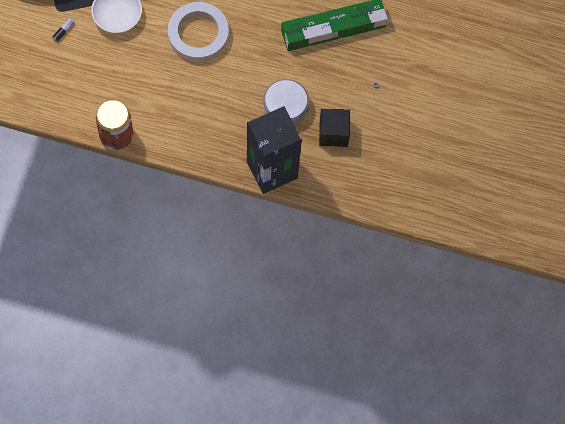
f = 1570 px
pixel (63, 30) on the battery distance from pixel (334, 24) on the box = 0.51 metres
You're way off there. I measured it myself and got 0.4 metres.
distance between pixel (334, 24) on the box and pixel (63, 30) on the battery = 0.4 metres
